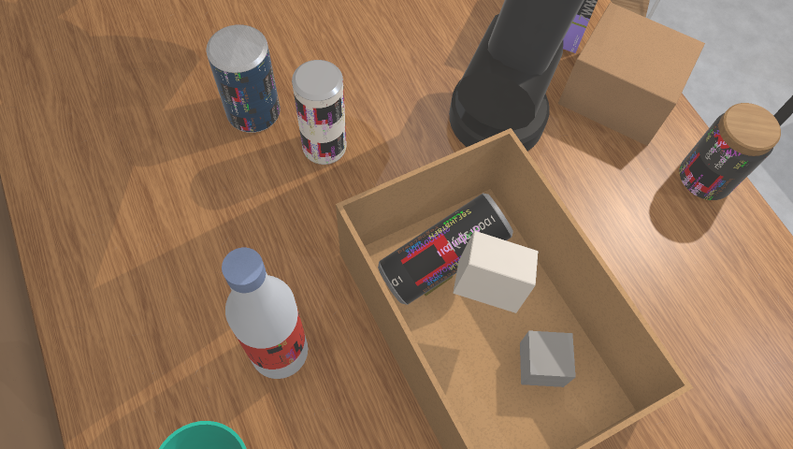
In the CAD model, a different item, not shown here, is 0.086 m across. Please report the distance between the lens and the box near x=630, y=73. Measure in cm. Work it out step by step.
Physical span ≈ 12.0 cm
Edges: (582, 50), (679, 96)
Span in pixels = √((679 − 582)² + (96 − 50)²) = 107 px
Focal length ≈ 670 px
Distance = focal length × physical span / span in pixels = 670 × 12.0 / 107 = 75.1 cm
